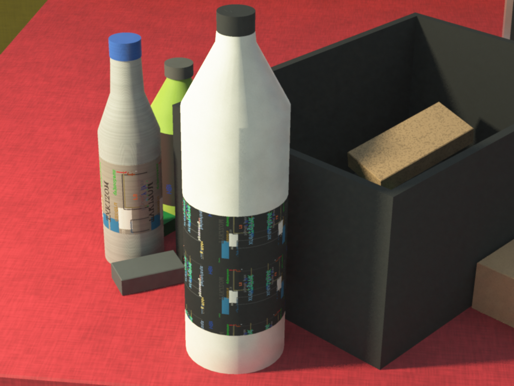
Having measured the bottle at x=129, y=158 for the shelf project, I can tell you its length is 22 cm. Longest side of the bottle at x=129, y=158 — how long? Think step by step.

Physical size ≈ 22.0 cm (your figure)
Answer: 22.0 cm
